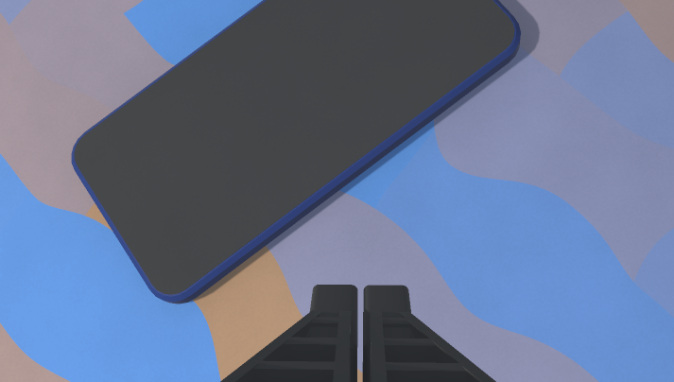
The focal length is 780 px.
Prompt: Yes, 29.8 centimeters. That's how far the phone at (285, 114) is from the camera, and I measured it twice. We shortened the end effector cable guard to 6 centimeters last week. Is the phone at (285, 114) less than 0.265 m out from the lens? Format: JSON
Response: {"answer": false}

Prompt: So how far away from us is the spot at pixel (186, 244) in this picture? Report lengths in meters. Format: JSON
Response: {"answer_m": 0.291}

